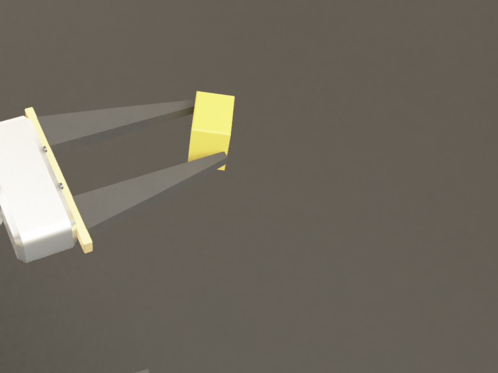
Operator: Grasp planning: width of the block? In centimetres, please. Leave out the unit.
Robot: 2.8
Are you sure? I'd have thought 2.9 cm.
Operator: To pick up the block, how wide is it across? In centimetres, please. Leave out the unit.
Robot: 2.8
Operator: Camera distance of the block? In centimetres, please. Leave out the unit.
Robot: 61.7
